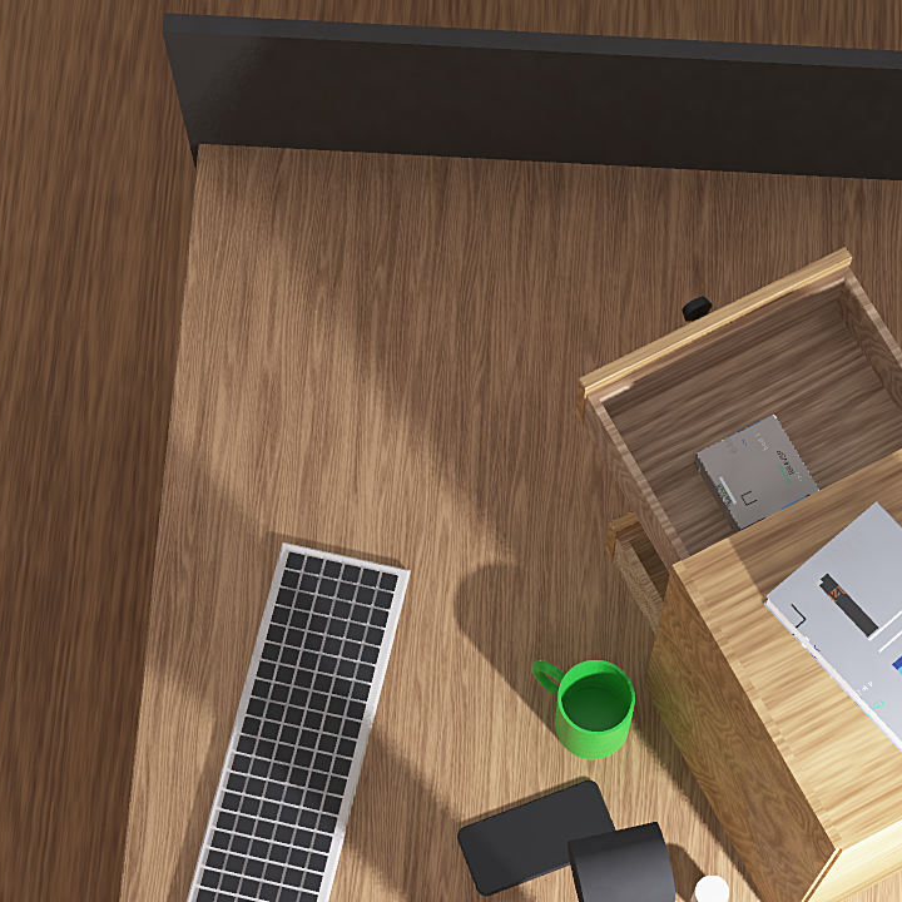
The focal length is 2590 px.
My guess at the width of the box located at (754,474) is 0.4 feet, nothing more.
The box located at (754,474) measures 0.3 feet across.
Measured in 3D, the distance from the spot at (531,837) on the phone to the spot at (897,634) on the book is 1.7 feet.
